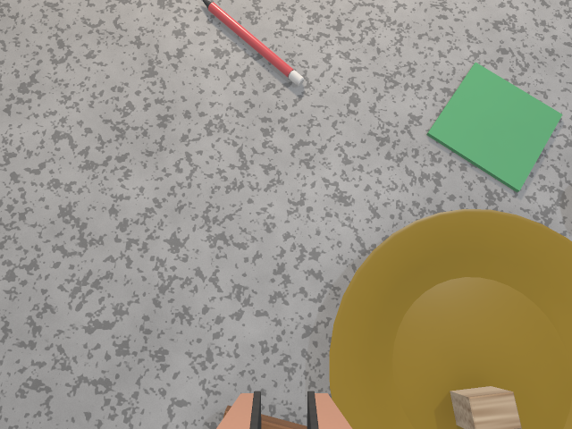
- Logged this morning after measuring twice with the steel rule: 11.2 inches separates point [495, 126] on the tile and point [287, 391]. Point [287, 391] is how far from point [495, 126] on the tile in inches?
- 11.2 inches
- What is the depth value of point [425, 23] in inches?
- 15.3 inches
